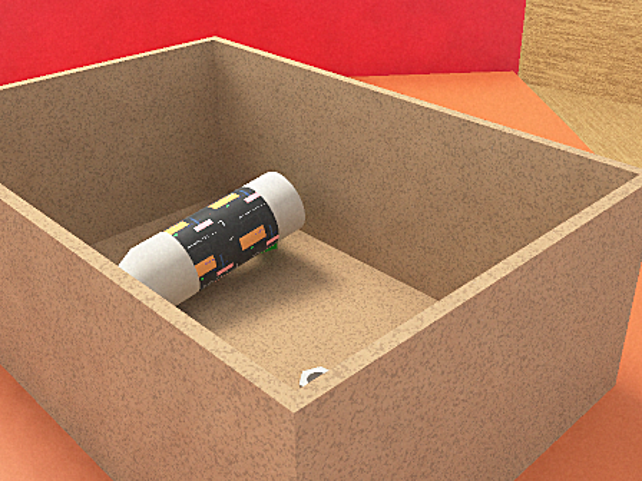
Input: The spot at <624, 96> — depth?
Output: about 413.3 cm
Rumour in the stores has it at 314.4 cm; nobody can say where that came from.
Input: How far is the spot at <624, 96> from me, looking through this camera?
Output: about 413.3 cm
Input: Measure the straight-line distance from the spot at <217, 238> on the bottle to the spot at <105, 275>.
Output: about 32.8 cm
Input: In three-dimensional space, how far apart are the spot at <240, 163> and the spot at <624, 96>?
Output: about 360 cm
